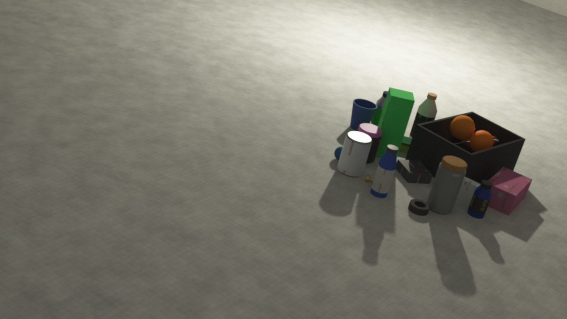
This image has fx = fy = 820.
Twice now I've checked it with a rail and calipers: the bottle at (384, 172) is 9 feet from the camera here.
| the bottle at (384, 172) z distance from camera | 9 feet |
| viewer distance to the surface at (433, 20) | 17 feet |
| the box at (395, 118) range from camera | 10 feet |
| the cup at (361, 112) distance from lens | 11 feet |
